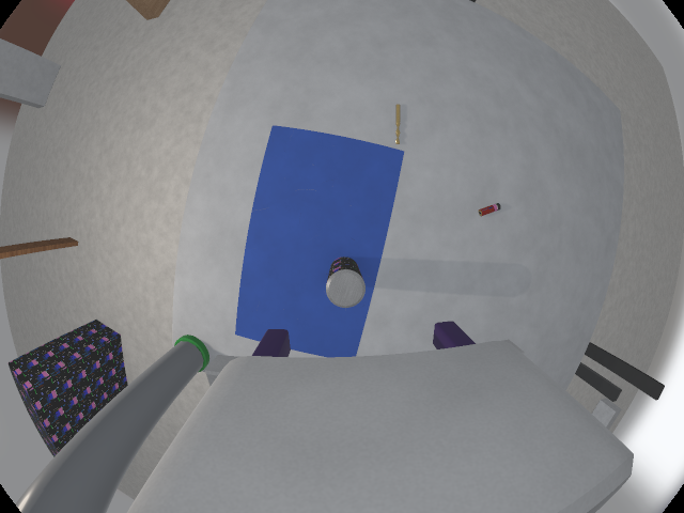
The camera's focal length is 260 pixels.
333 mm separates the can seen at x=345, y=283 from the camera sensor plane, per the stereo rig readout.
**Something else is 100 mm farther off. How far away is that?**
433 mm

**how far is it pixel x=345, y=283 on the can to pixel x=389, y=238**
approximately 166 mm

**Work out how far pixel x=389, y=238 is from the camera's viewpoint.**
approximately 460 mm

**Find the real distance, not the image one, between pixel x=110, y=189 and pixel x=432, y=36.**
approximately 1752 mm

